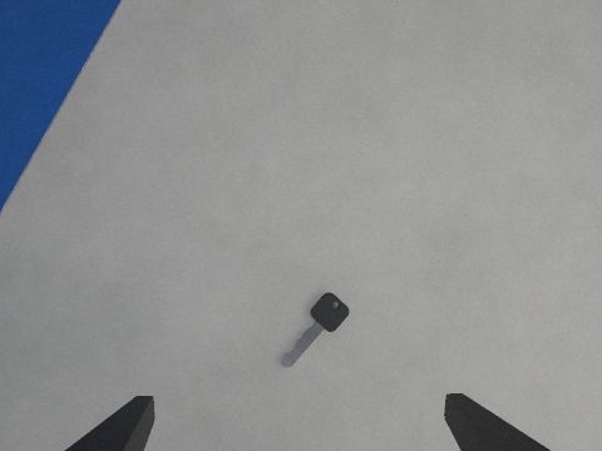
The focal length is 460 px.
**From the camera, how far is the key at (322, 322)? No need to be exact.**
28 cm

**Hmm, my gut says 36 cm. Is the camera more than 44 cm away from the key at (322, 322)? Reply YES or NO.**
NO

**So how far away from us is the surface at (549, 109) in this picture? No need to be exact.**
31 cm

